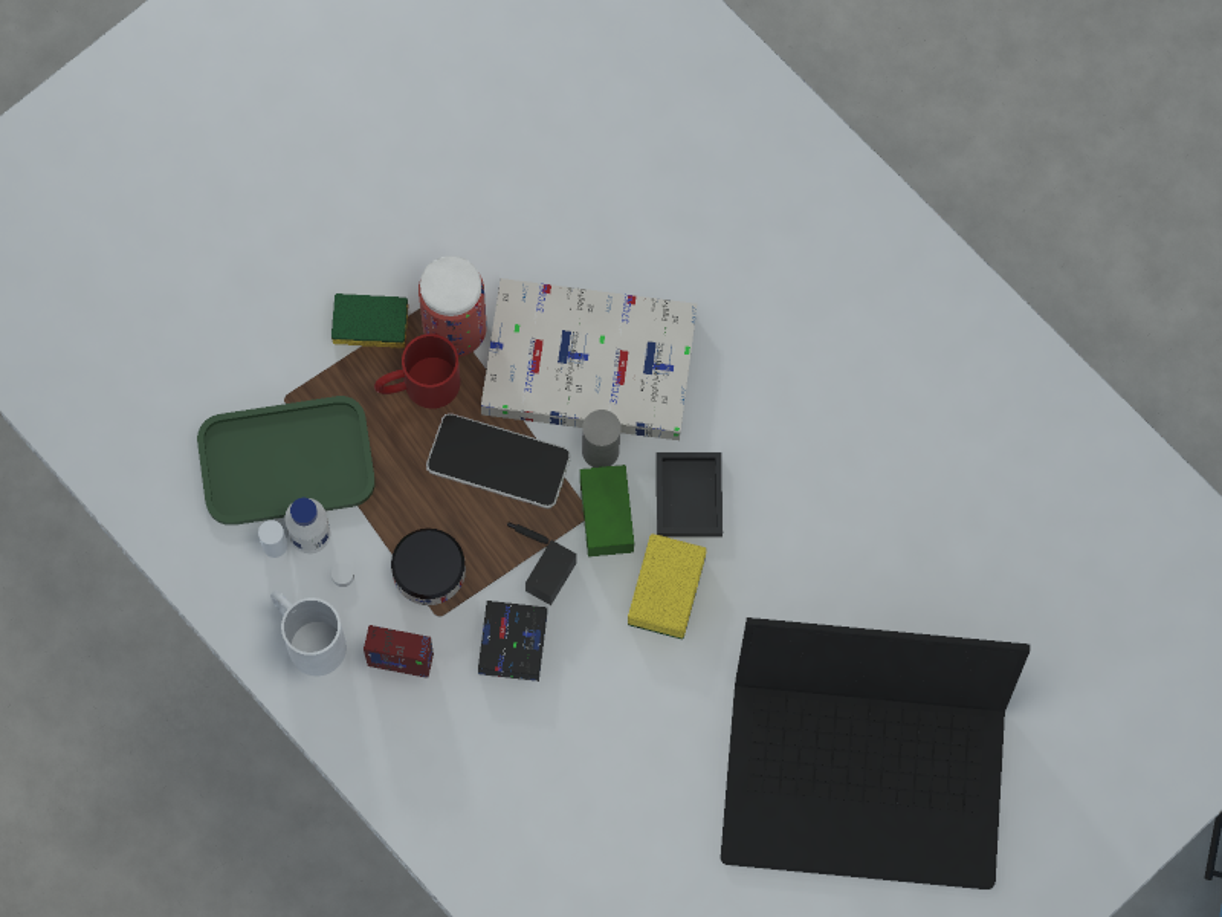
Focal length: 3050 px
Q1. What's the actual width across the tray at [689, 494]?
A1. 8 centimeters

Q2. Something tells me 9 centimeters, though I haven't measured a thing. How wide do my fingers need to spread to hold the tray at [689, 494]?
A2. 8 centimeters

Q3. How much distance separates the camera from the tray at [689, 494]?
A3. 357 centimeters

